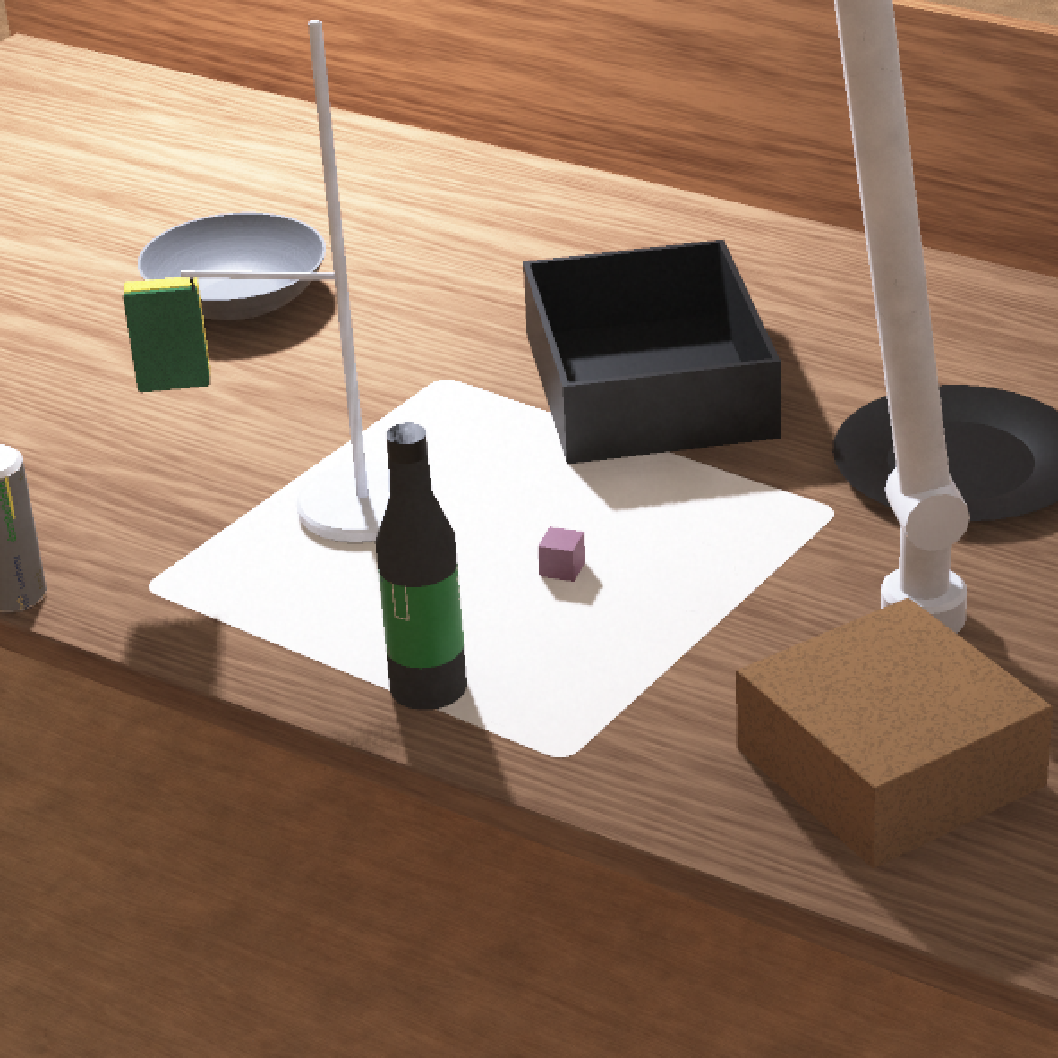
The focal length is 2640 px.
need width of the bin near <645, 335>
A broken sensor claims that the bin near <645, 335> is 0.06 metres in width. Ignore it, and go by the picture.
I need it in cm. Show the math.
Distance from the camera ≈ 237.9 cm
Edge pixels: (536, 364), (767, 335)
Apparent span = √((767 − 536)² + (364 − 335)²) = 233 px
Physical span = distance from the camera × apparent span / focal length = 237.9 × 233 / 2640 = 21.0 cm
